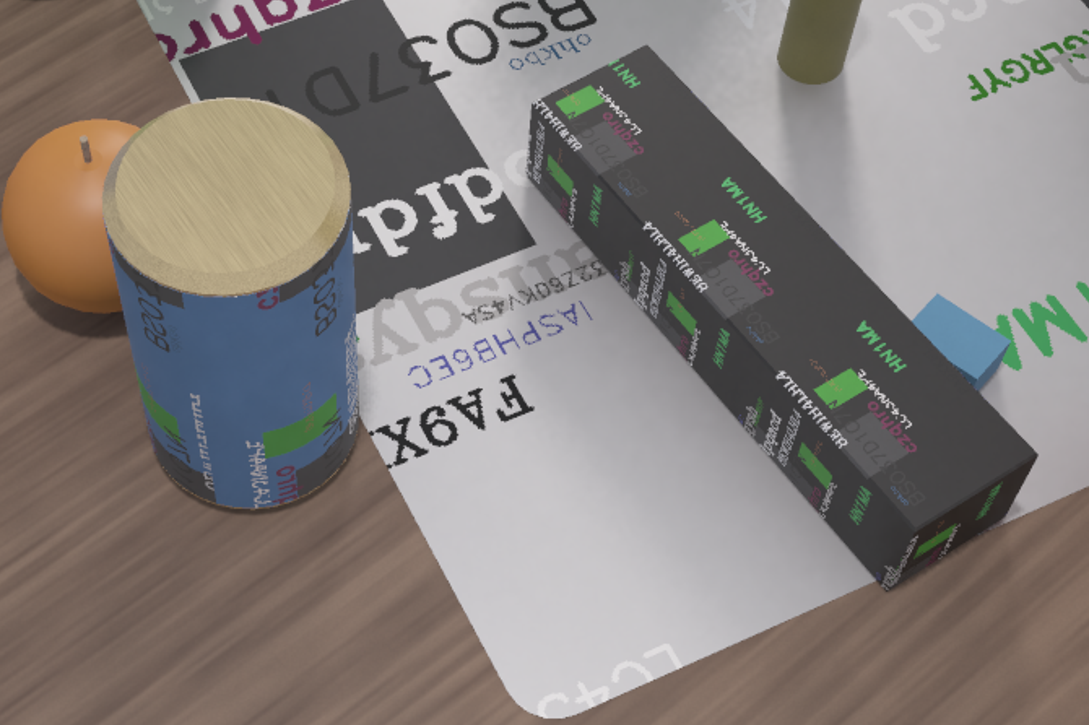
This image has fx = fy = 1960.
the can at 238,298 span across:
6.3 cm.
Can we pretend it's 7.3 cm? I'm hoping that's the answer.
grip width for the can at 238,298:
6.3 cm.
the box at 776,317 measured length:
19.1 cm.
